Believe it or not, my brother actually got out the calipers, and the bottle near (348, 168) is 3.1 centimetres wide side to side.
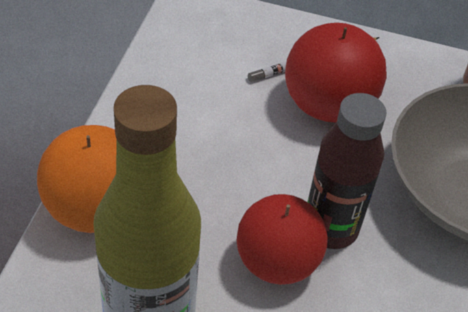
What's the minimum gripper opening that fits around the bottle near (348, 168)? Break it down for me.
Physical span = 3.1 cm (as stated)
There's nothing to calculate: the width is 3.1 cm.
